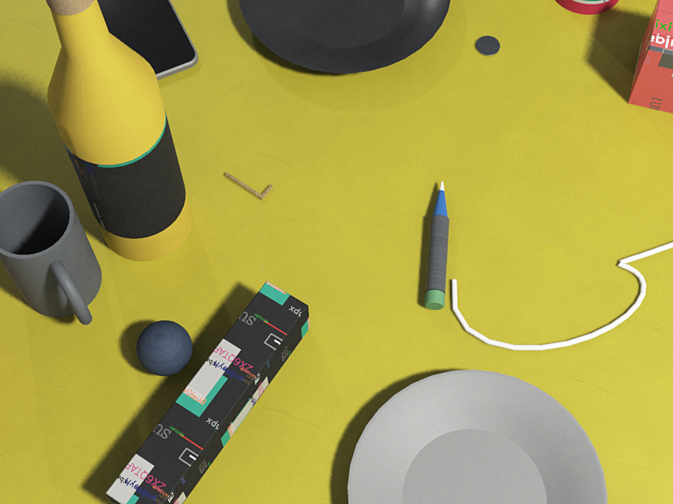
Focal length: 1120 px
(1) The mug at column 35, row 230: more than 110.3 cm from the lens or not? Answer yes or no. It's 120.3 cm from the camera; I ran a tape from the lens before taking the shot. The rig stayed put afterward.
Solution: Yes
